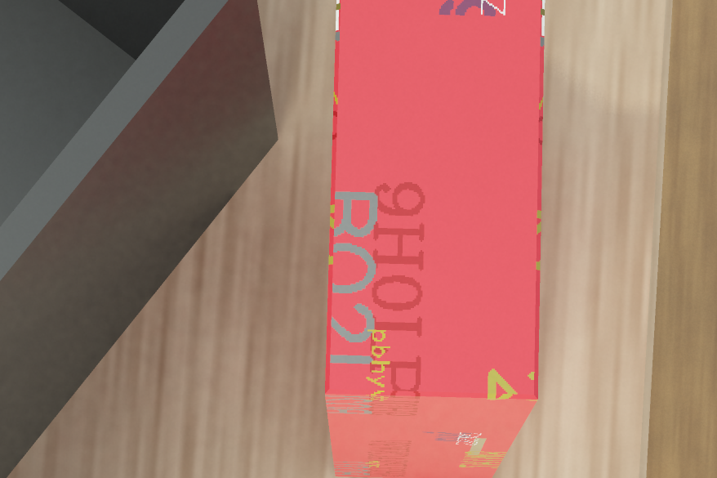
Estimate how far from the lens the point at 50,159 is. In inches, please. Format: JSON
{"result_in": 28.3}
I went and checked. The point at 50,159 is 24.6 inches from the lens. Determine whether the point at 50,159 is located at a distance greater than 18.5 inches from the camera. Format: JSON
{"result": true}
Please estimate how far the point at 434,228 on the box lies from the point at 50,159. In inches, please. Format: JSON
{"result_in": 7.6}
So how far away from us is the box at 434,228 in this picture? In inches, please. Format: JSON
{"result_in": 17.8}
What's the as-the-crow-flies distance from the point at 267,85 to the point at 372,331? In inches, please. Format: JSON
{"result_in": 5.2}
